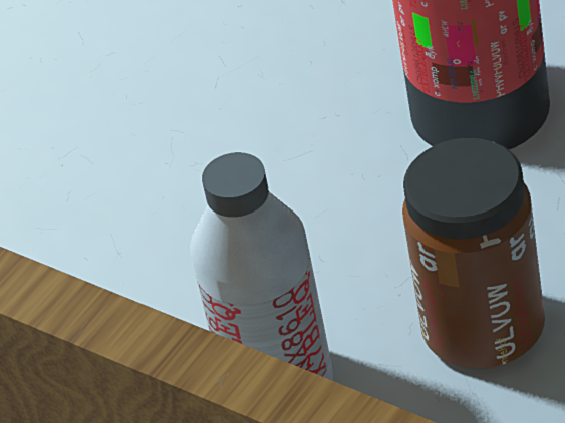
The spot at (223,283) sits 1.38 metres from the camera.
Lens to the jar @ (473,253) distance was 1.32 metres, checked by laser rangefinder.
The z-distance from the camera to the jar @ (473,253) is 1.32 metres.
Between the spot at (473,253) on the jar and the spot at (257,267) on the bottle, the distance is 0.1 metres.
